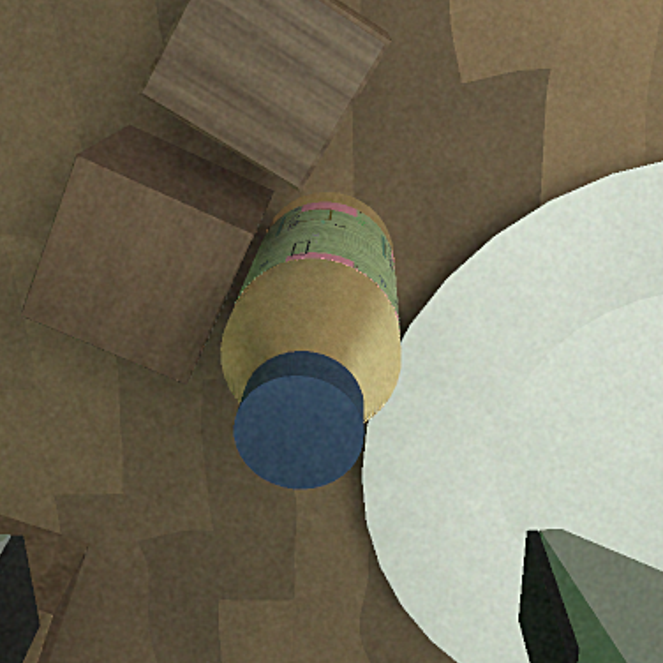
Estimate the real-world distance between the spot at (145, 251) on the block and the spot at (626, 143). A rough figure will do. Around 7 inches.
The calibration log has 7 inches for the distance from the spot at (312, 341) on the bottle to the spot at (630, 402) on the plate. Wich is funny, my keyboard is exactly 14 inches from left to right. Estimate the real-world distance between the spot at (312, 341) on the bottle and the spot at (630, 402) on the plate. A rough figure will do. You said it's 7 inches.
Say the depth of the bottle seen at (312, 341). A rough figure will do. The depth is 8 inches.
